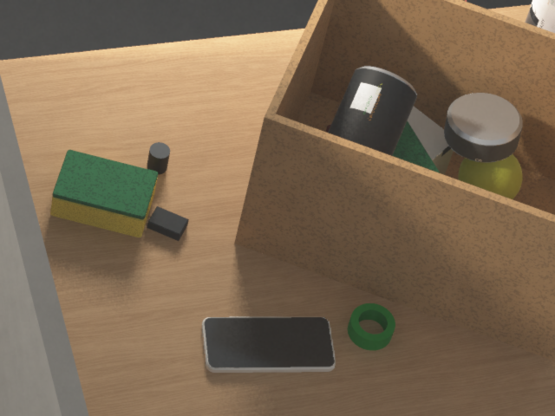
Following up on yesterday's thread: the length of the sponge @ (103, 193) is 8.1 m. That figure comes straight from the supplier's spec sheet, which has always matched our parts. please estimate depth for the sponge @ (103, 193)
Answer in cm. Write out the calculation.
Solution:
8.1 m can't be right, so I'll go by the picture.
Actual size: about 10.7 cm
Endpoints: (56, 181), (150, 205)
Apparent size = sqrt((150 - 56)^2 + (205 - 181)^2) = 97 px
Focal length: about 1960 px
Distance = focal length * actual size / apparent size = 1960 * 10.7 / 97 = 216.2 cm
